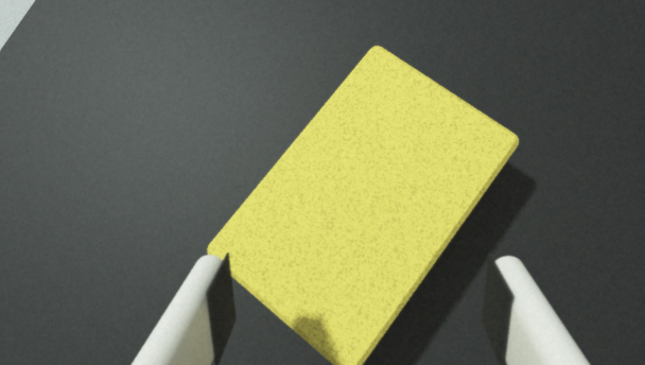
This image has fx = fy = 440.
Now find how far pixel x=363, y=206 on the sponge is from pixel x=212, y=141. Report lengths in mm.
About 91 mm
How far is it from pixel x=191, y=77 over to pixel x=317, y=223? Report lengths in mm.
About 113 mm
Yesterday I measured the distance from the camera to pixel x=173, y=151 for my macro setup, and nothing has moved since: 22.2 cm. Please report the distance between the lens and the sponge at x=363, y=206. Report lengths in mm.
About 174 mm
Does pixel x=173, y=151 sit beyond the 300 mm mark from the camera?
No
